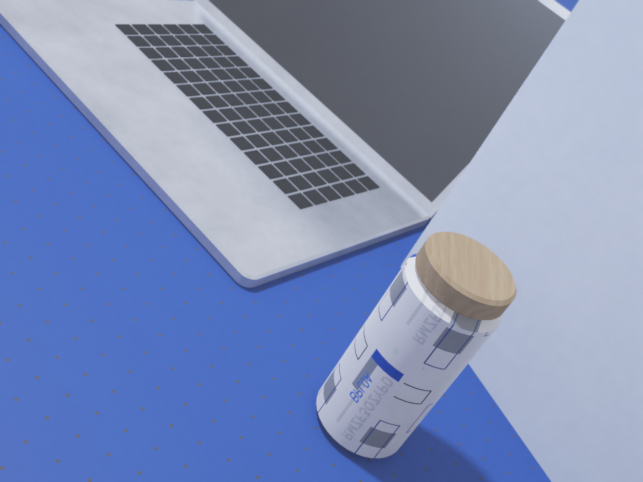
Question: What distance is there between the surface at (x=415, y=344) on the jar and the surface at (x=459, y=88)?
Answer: 37.7 cm

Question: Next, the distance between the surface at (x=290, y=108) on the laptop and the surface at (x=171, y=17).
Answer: 15.9 cm

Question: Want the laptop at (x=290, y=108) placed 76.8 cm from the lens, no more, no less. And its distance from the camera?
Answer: 76.3 cm

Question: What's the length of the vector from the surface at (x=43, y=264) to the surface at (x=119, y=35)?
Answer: 30.9 cm

